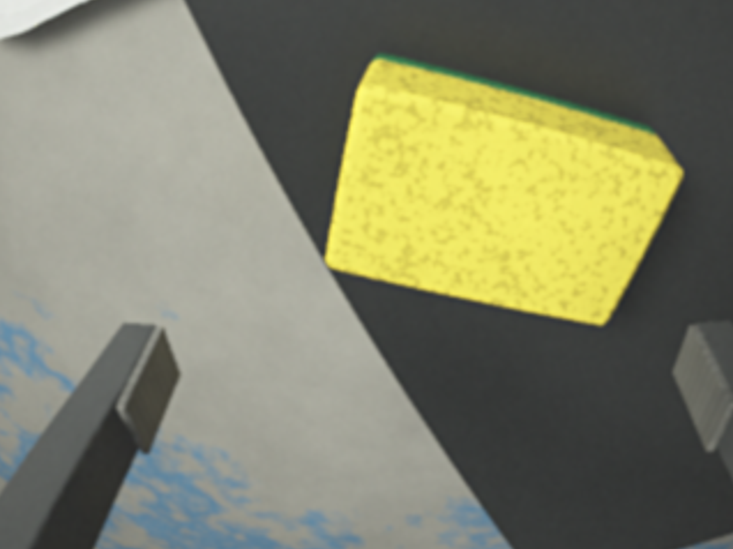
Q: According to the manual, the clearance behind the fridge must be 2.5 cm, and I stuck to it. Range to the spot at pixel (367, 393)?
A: 25.3 cm.
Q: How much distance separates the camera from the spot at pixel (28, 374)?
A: 29.6 cm.
